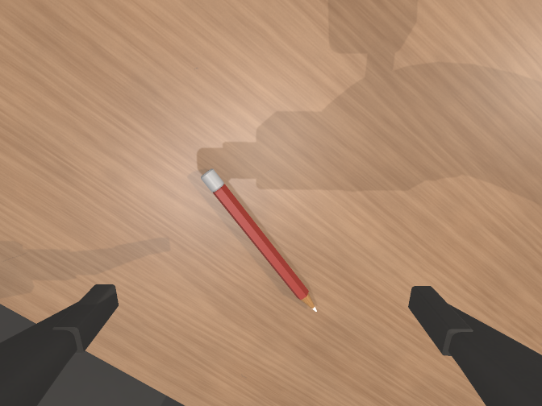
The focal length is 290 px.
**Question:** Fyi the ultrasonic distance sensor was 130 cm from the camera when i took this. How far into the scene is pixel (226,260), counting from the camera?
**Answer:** 21.1 cm

